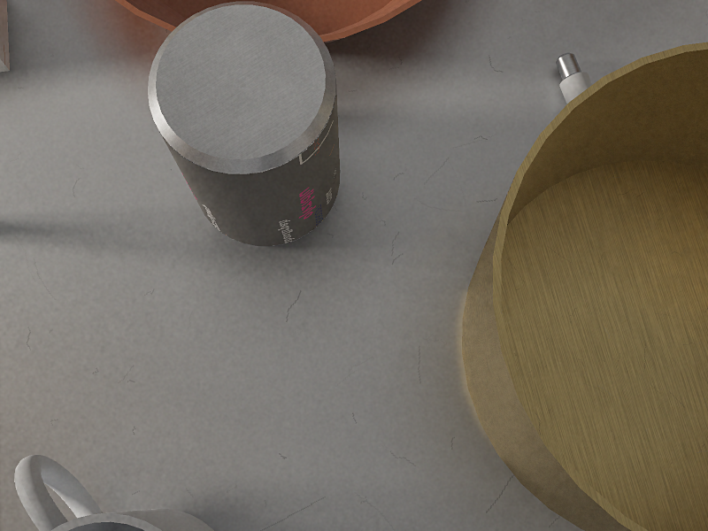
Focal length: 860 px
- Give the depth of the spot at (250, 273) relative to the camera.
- 42.9 cm
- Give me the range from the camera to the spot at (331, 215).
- 43.7 cm
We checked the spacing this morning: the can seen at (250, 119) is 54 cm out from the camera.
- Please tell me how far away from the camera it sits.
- 54 cm
